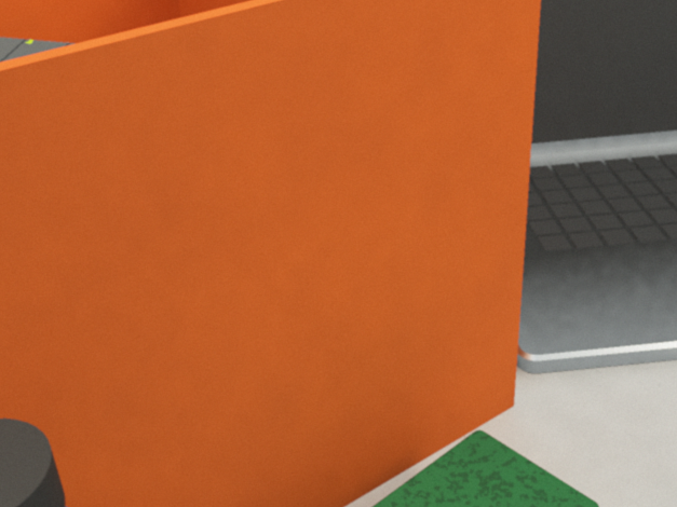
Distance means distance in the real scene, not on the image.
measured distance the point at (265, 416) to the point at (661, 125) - 43.4 centimetres
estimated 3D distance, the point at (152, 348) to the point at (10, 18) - 30.1 centimetres
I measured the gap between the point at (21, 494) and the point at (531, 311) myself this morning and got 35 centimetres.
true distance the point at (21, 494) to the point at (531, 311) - 35 centimetres
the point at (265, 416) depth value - 32.4 centimetres
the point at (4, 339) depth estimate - 24.7 centimetres
